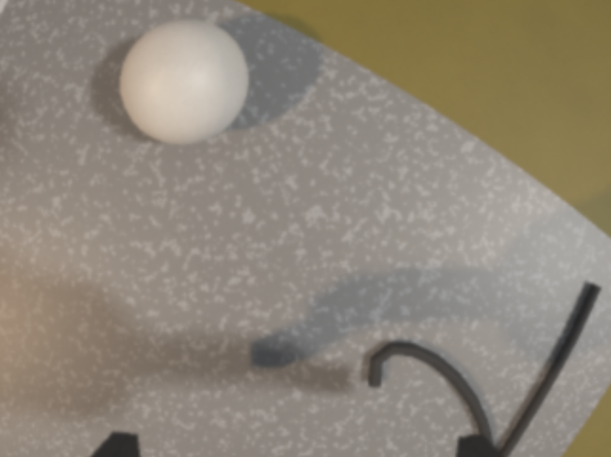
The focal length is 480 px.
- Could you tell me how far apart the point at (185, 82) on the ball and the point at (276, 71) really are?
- They're about 4 centimetres apart.
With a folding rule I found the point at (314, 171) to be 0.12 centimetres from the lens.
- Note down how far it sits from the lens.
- That 0.12 centimetres doesn't fit this picture. I'd estimate 16 centimetres.
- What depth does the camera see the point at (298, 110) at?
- Estimated at 16 centimetres.
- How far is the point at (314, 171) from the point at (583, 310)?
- It comes to 12 centimetres.
